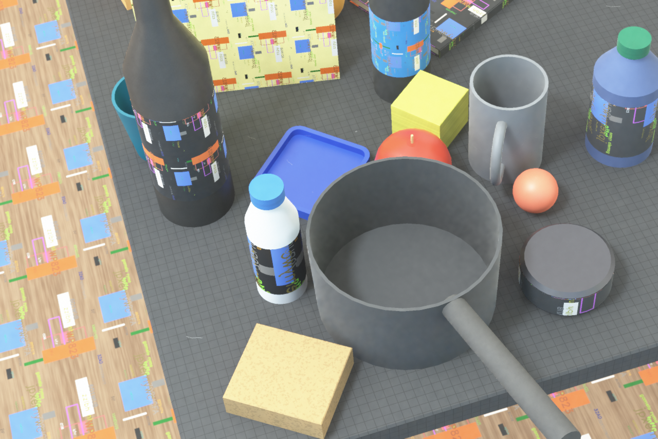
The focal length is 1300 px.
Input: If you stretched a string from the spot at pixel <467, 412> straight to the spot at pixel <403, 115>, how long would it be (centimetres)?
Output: The 3D distance between the spot at pixel <467, 412> and the spot at pixel <403, 115> comes to 31 centimeters.
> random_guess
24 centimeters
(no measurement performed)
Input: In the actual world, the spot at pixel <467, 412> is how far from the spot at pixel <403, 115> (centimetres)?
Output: Between the spot at pixel <467, 412> and the spot at pixel <403, 115>, the distance is 31 centimeters.
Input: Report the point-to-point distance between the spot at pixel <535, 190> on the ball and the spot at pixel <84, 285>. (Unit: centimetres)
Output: Going straight from the spot at pixel <535, 190> on the ball to the spot at pixel <84, 285> covers 137 centimeters.
